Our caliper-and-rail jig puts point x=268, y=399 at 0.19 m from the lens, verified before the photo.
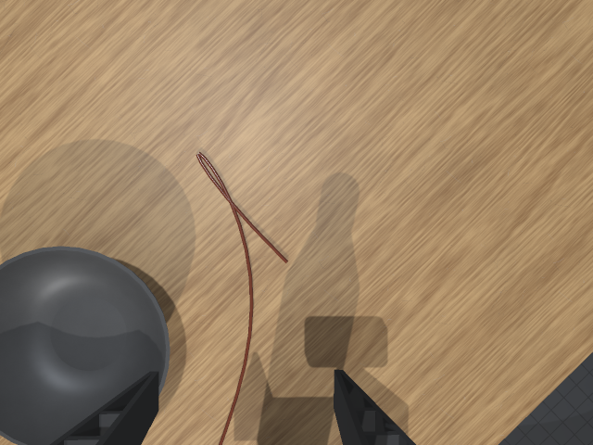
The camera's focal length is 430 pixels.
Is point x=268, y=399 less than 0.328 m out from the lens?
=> Yes.
